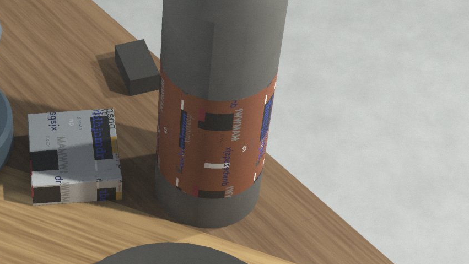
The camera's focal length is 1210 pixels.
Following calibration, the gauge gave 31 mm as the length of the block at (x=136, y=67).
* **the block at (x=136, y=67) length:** 31 mm
